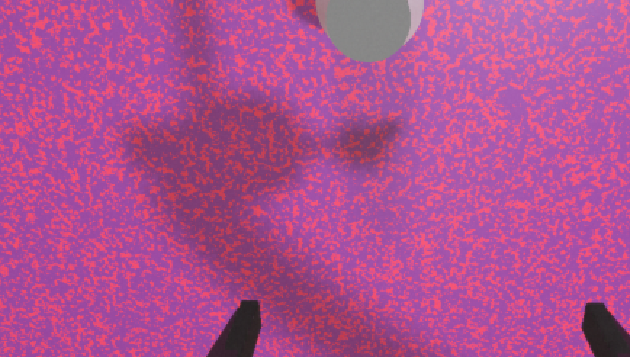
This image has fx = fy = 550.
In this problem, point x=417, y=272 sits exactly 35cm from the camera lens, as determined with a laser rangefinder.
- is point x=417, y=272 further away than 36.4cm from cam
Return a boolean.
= False
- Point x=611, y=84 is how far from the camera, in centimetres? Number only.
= 28.3
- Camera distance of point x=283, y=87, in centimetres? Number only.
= 30.5
